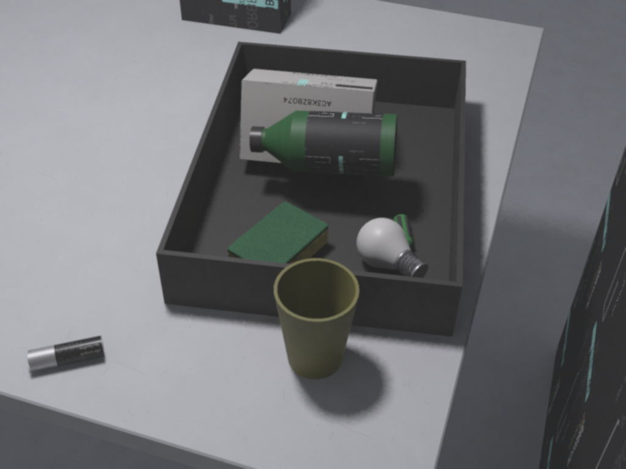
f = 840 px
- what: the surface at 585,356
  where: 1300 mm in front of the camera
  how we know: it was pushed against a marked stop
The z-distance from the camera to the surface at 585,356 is 1300 mm.
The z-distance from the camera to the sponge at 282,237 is 916 mm.
